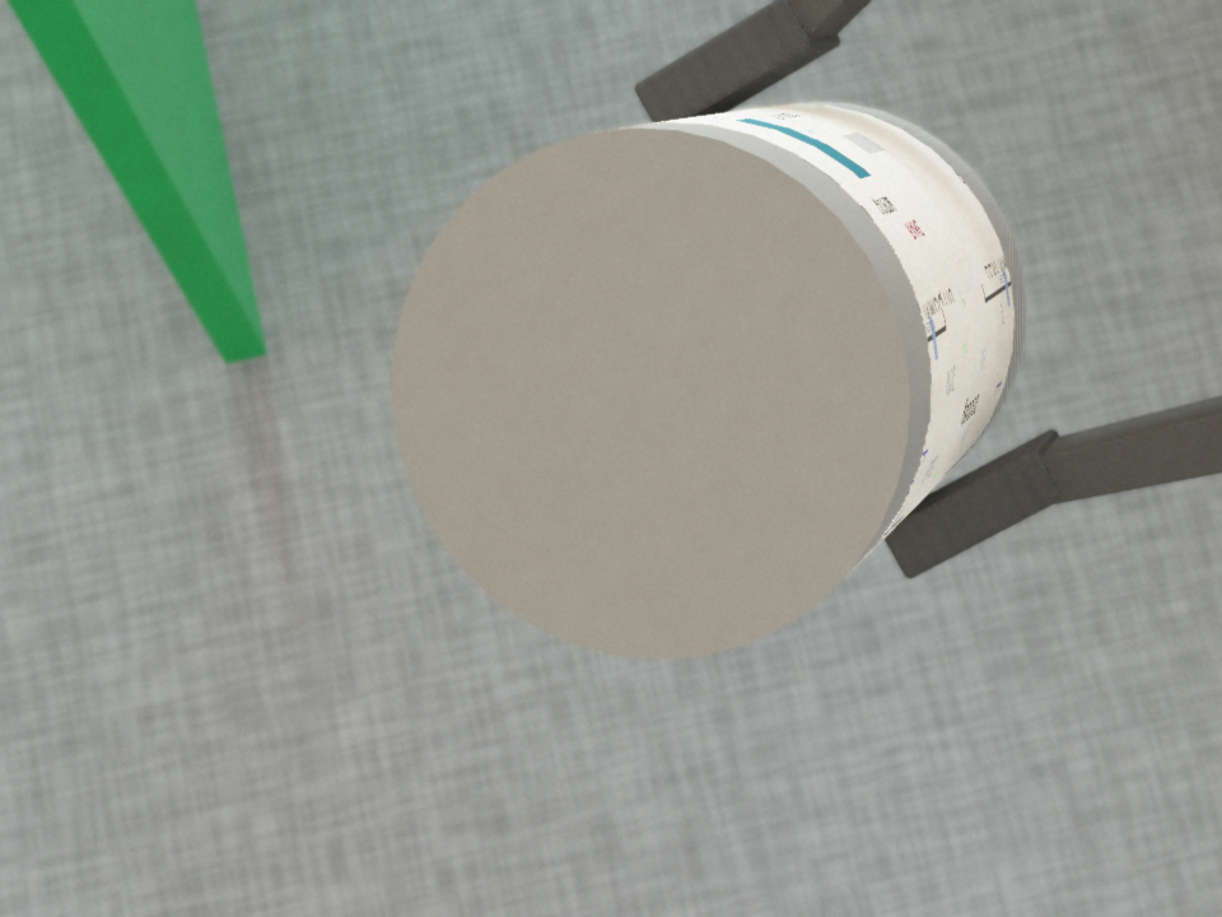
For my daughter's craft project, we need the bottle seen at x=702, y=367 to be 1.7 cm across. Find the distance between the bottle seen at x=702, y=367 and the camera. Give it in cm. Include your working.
Physical size ≈ 6.0 cm
Edges: (676, 119), (751, 643)
Apparent size = √((751 - 676)² + (643 - 119)²) = 529 px
Focal length ≈ 2730 px
Depth = focal length × physical size / apparent size = 2730 × 6.0 / 529 = 31.0 cm
